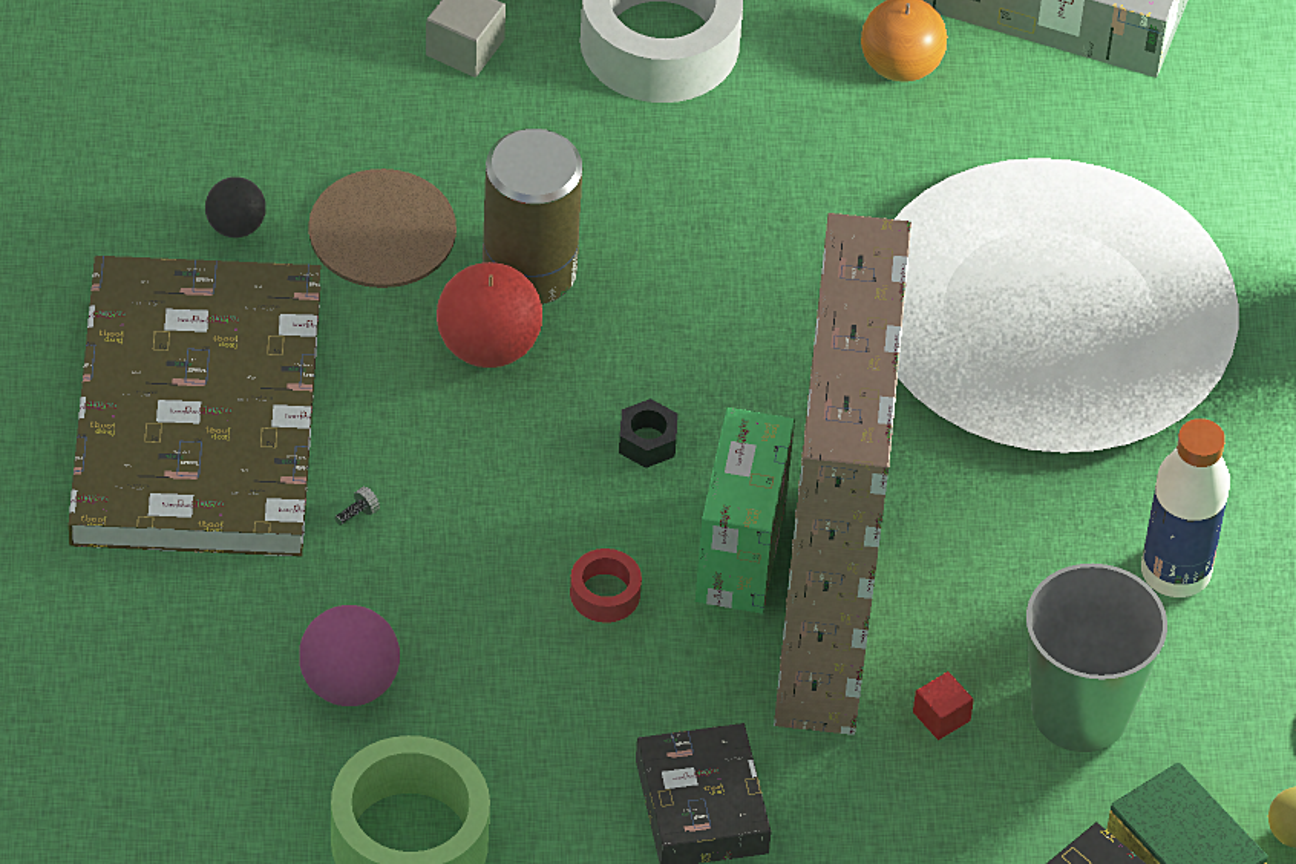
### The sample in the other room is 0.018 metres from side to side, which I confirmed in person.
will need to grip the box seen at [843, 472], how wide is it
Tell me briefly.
Roughly 0.05 metres.

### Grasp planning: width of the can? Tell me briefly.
Just about 0.06 metres.

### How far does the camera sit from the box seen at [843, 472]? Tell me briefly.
Close to 3.77 metres.

